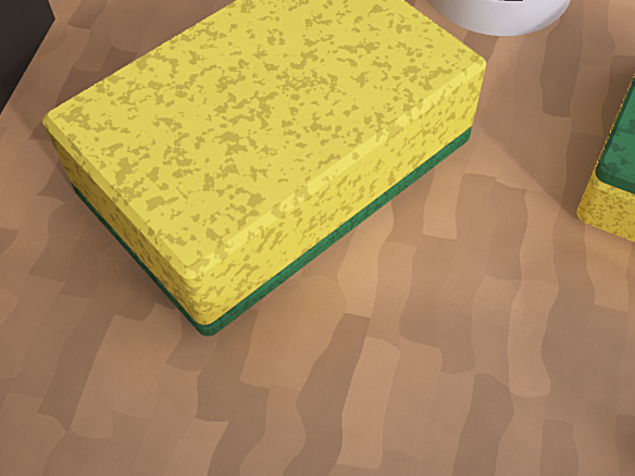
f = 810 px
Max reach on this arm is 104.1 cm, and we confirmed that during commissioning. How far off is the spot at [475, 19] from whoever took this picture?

26.6 cm

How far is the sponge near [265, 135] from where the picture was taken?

20.5 cm

